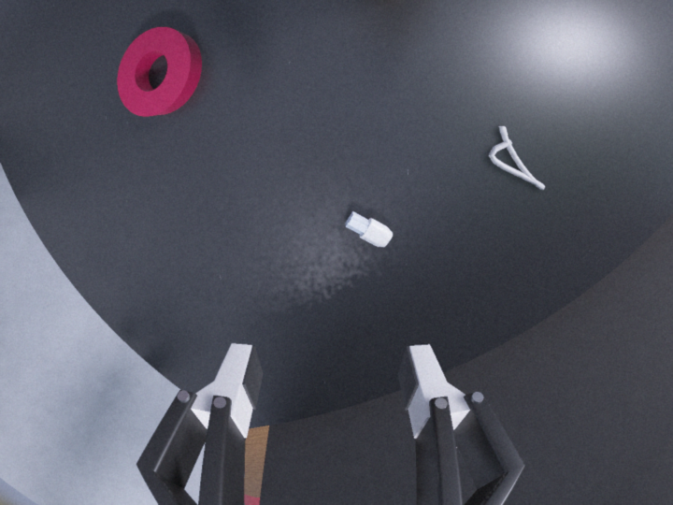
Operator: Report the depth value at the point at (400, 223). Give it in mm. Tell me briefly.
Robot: The point at (400, 223) sits about 221 millimeters away.
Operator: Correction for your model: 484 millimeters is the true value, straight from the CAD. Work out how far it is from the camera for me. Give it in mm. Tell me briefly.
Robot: It's 484 millimeters away.
